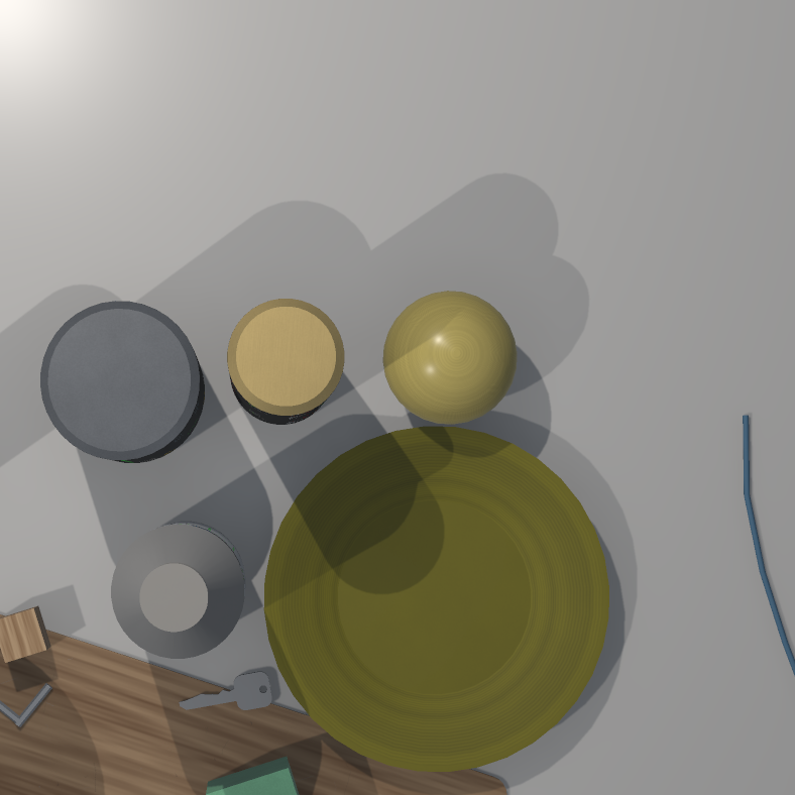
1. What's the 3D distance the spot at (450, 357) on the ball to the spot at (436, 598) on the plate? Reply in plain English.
In the real scene, the spot at (450, 357) on the ball and the spot at (436, 598) on the plate are separated by 13.4 centimeters, point to point.
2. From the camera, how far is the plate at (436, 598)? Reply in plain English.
Seen from the camera, the plate at (436, 598) lies at a depth of 100.8 centimeters.
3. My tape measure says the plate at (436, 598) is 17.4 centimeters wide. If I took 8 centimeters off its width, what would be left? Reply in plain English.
Going by the figure you gave, it's 9.4 centimeters.
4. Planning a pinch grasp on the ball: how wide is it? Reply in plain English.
In reality, the ball is 6.5 centimeters wide.
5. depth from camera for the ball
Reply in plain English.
The ball sits 94.9 centimeters from the camera.
